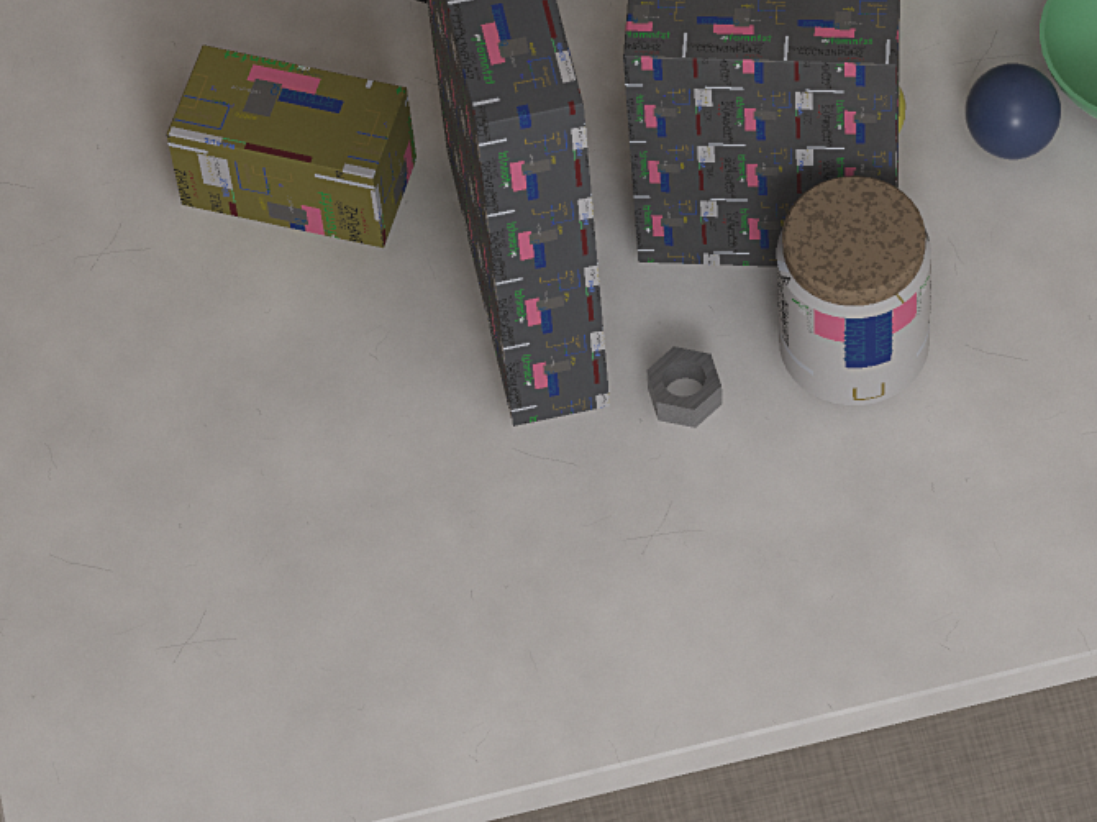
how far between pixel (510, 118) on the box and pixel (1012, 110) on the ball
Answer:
Roughly 1.3 feet
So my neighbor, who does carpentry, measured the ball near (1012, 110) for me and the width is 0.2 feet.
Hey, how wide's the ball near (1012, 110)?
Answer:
0.2 feet
